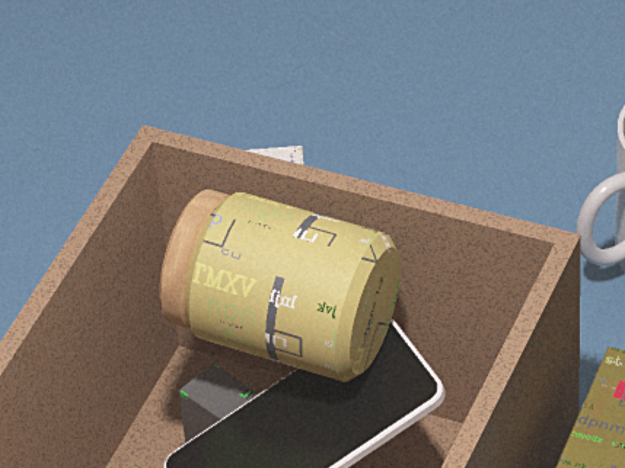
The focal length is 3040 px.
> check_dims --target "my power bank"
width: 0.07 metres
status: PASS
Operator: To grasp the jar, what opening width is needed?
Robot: about 0.08 metres
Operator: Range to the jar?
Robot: about 1.6 metres
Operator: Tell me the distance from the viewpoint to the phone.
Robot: about 1.64 metres
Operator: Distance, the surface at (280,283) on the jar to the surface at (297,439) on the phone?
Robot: about 0.1 metres
